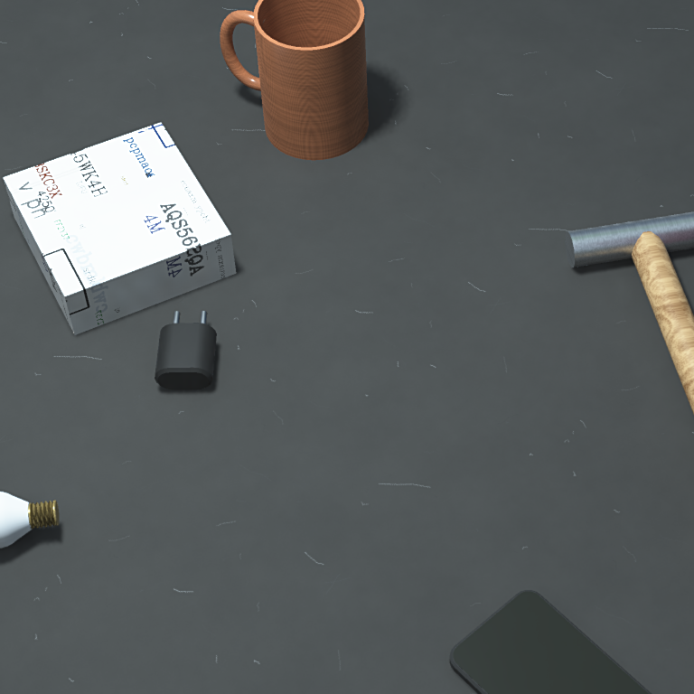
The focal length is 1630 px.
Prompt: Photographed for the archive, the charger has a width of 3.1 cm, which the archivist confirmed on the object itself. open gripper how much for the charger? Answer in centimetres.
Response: 3.1 cm

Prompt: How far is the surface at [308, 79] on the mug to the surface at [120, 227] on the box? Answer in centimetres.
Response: approximately 14.3 cm

